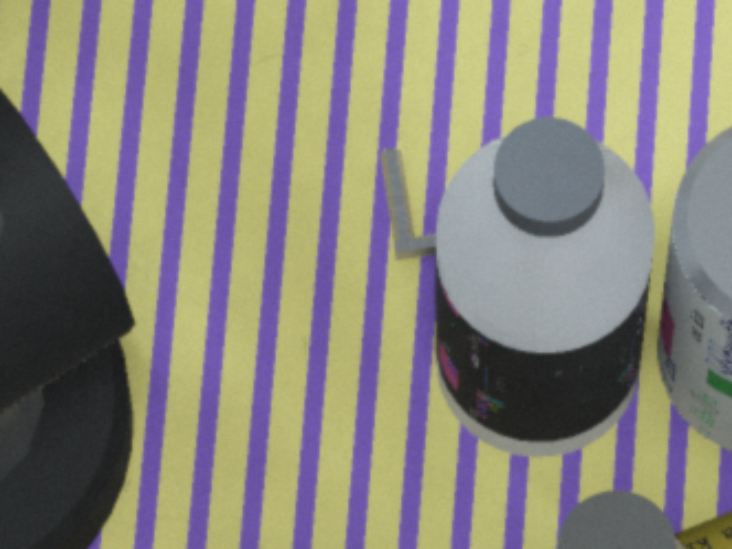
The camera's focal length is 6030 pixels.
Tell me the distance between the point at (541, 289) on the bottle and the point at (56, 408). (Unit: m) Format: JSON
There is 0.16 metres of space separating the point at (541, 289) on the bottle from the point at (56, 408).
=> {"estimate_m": 0.16}
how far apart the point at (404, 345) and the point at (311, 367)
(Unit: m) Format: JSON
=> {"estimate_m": 0.03}
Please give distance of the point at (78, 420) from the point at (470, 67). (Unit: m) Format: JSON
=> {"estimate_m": 0.16}
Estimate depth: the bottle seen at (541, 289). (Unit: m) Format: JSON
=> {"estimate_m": 1.58}
